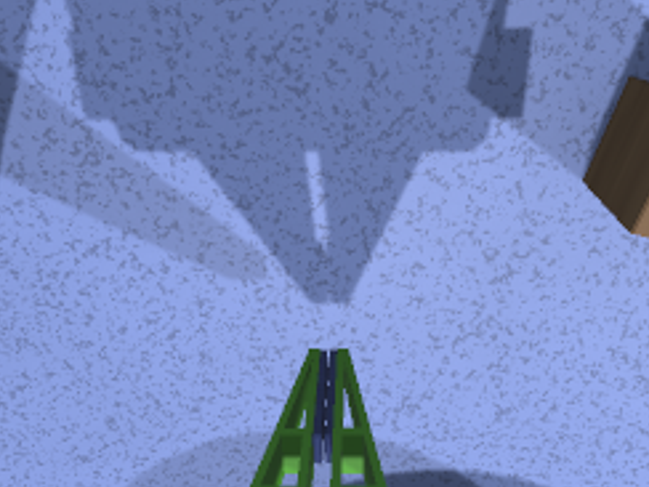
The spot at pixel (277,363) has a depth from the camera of 18cm.
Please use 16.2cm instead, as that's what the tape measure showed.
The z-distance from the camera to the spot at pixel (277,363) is 16.2cm.
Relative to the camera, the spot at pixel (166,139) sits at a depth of 12.9cm.
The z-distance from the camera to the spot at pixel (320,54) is 11.7cm.
